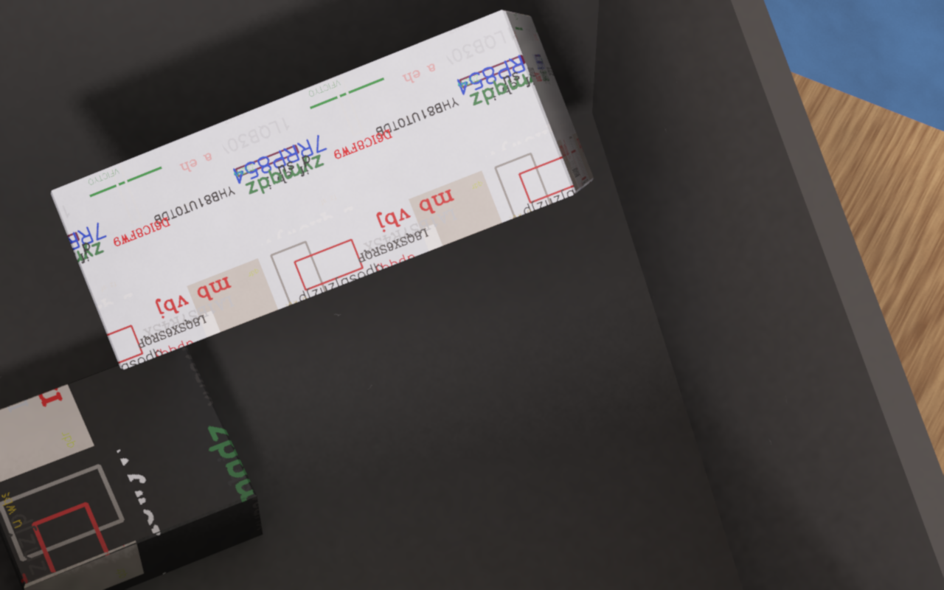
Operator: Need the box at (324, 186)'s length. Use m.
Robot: about 0.172 m
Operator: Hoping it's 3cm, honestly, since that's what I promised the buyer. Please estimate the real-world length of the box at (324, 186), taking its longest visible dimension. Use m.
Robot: about 0.172 m
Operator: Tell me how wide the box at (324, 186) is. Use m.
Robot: about 0.062 m
